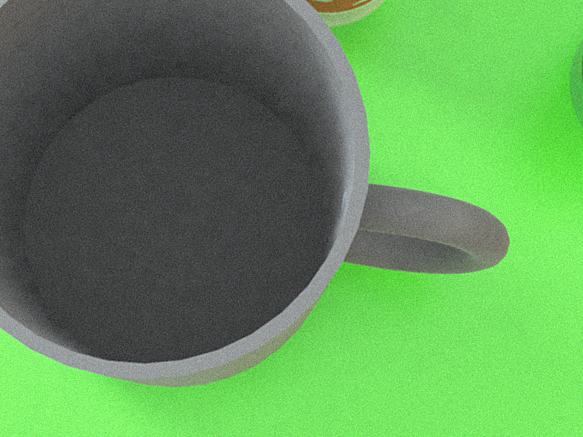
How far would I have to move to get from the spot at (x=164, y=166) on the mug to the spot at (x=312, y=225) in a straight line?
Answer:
1.7 in
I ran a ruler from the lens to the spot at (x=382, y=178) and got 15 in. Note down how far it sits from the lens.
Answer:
15 in
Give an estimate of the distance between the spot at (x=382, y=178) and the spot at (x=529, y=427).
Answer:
3 in
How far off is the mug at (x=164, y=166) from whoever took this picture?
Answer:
14.8 in
